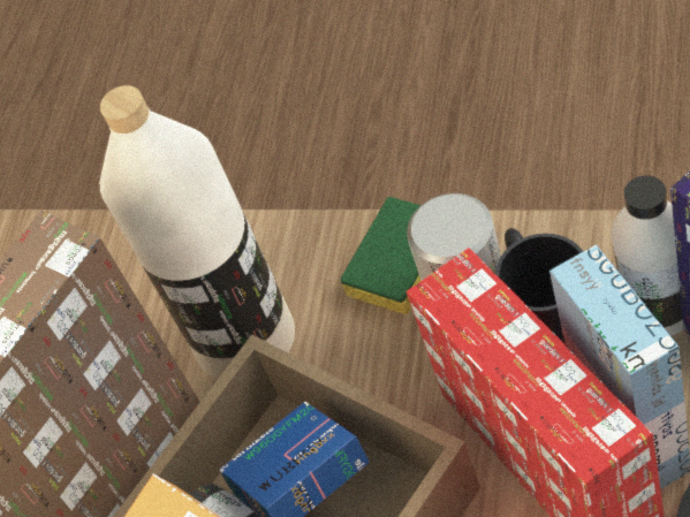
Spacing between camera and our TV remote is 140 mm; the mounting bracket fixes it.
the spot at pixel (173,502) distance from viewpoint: 1058 mm
